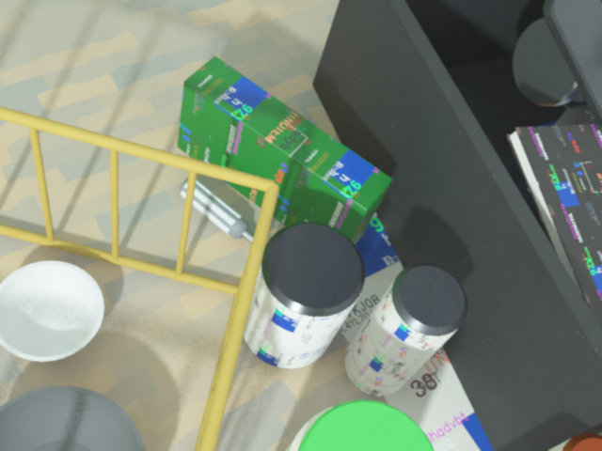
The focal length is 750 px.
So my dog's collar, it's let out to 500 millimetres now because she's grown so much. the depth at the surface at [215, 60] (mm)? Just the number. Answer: 620
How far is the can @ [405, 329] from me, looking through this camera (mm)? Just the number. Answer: 492
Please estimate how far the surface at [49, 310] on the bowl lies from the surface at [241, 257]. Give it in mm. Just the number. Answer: 159
